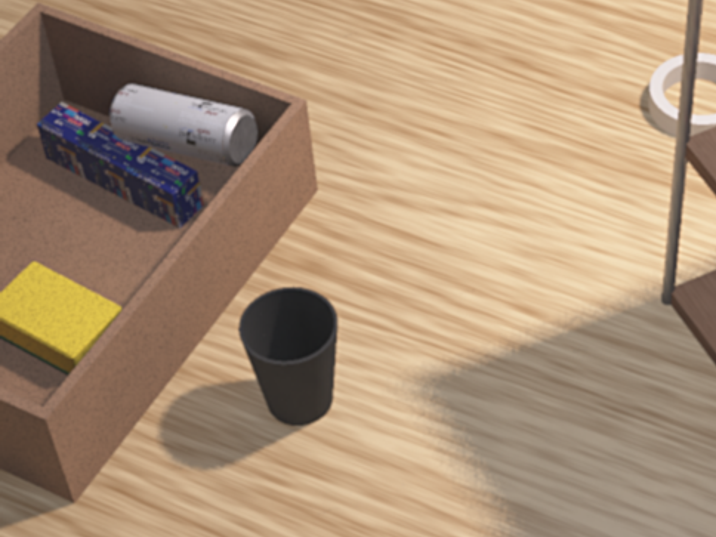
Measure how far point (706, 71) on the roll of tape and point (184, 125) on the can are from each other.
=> Looks like 0.53 meters.
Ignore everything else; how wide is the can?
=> 0.05 meters, roughly.
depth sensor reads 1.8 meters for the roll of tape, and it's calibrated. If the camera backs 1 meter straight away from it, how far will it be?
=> That would be 2.8 meters.
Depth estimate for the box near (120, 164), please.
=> The camera is 1.68 meters from the box near (120, 164).
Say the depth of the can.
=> That's 1.63 meters.
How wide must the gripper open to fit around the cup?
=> 0.07 meters wide.
